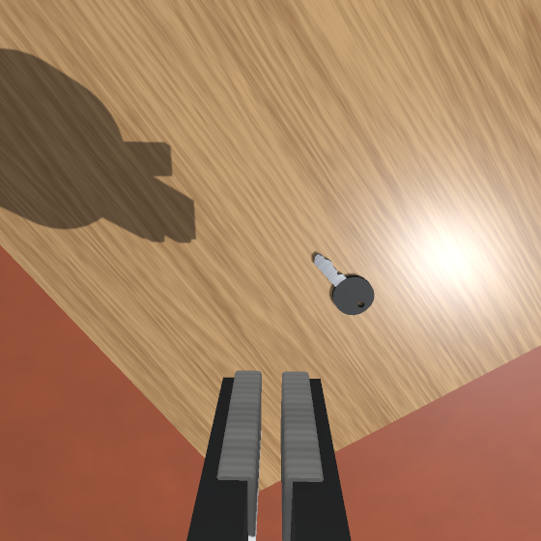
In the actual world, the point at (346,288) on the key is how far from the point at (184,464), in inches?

7

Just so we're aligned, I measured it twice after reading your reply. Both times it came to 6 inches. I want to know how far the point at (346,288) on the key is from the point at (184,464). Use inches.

6

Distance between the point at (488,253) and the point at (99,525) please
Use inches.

11.6

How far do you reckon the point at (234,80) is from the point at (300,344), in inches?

5.3

